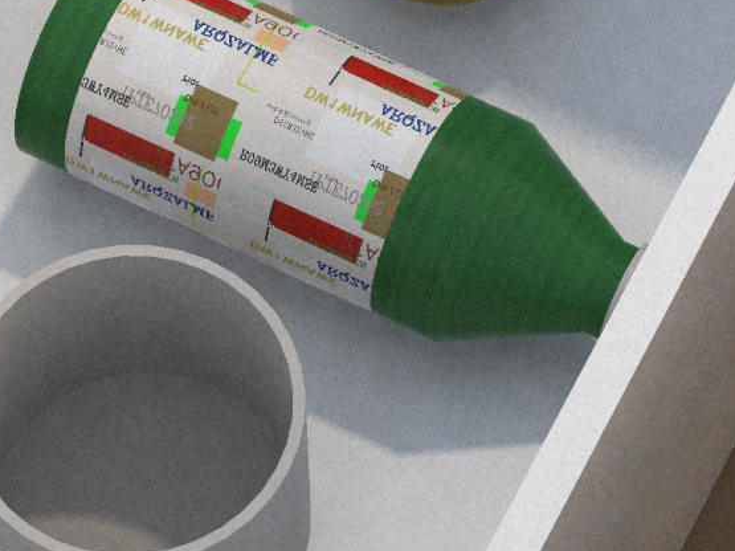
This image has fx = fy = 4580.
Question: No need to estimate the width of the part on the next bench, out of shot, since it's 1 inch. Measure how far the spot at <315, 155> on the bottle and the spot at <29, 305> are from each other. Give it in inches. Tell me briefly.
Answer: Close to 3.3 inches.

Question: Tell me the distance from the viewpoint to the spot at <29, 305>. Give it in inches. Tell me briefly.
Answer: Close to 45 inches.

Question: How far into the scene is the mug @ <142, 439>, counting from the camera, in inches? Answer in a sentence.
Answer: Its depth is about 47.1 inches.

